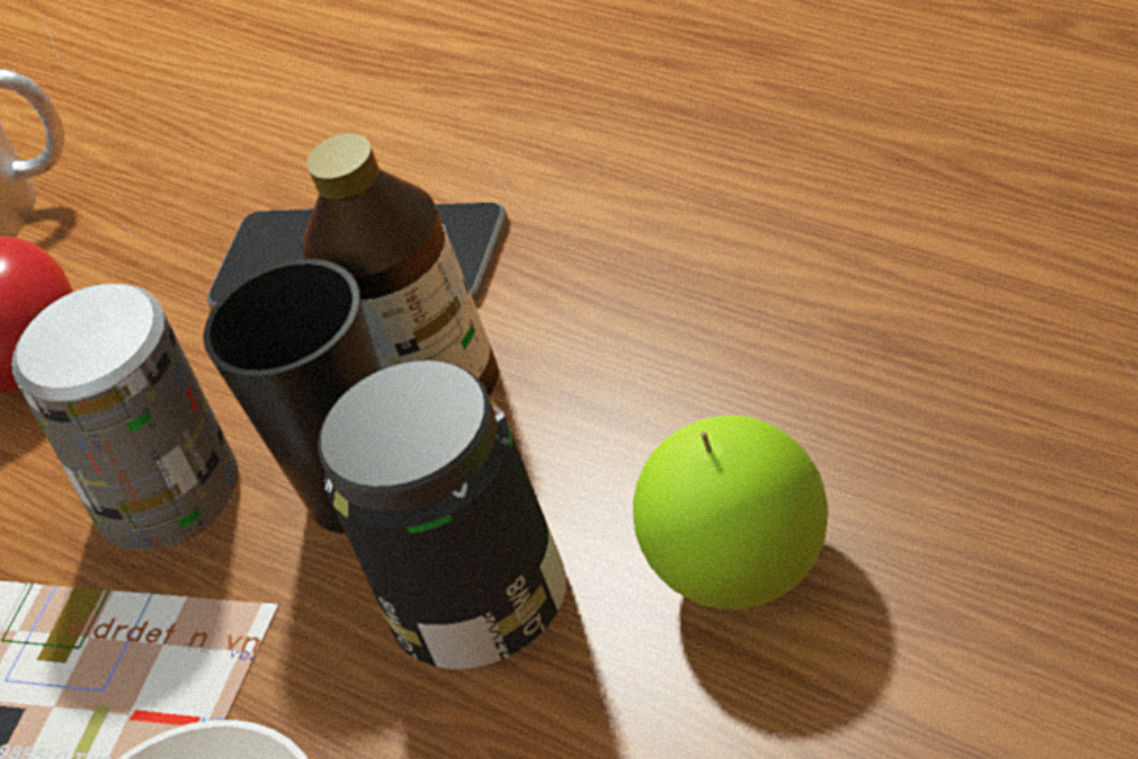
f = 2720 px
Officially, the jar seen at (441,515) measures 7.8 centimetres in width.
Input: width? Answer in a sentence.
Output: The physical width of the jar seen at (441,515) comes out to 7.8 centimetres.
